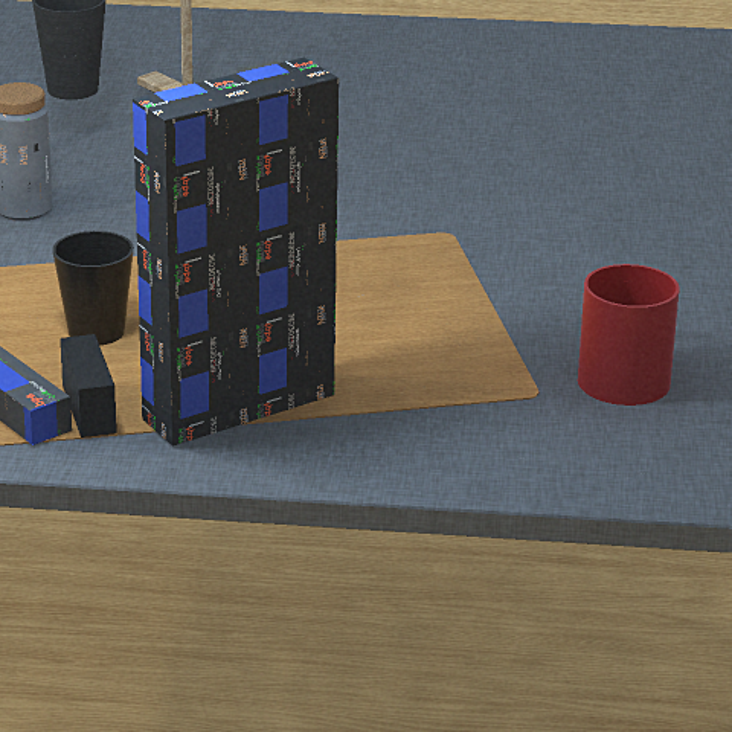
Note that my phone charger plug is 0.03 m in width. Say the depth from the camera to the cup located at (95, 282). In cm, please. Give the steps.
True size ≈ 7.0 cm
Edge pixels: (58, 283), (129, 291)
Size in pixels = √((129 - 58)² + (291 - 283)²) = 71 px
Focal length ≈ 2430 px
Depth = focal length · true size / size in pixels = 2430 · 7.0 / 71 = 239.6 cm
